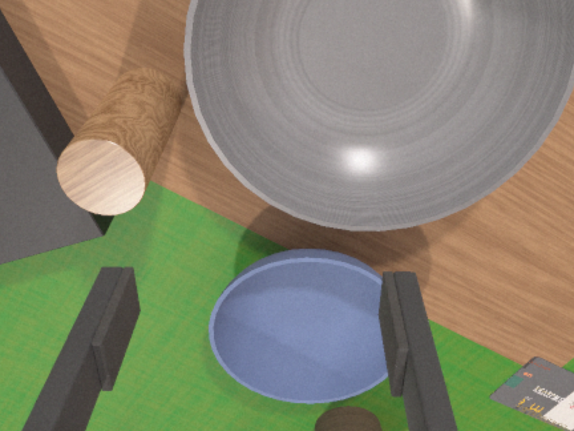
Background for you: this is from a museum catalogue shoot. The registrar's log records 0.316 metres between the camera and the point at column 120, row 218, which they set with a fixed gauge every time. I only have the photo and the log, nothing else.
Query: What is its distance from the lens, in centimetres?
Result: 31.6 centimetres
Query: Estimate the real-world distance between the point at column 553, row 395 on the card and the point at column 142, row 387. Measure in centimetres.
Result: 27.1 centimetres
